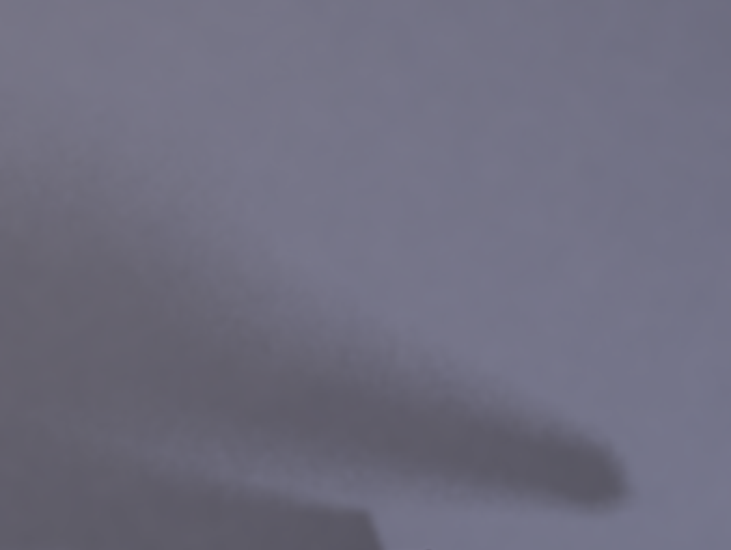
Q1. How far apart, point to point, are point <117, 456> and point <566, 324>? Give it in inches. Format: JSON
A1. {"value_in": 2.2}

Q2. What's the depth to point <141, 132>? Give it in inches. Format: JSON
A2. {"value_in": 4.8}

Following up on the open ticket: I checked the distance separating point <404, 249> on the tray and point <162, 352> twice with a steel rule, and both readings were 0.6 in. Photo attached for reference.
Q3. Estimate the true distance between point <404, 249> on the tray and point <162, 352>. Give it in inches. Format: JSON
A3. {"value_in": 0.6}

